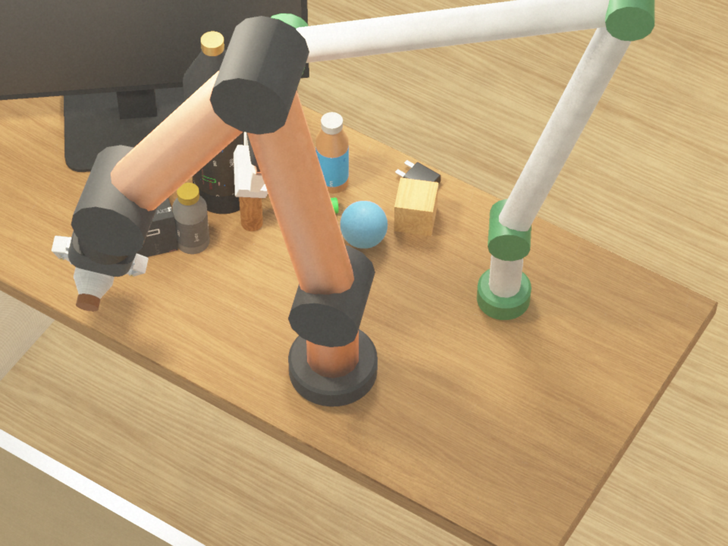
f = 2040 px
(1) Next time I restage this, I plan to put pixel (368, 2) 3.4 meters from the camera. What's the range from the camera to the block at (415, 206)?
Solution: 2.86 meters
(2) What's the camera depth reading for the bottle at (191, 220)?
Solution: 2.81 meters
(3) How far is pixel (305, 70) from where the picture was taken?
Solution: 2.96 meters
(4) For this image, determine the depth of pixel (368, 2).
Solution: 4.24 meters
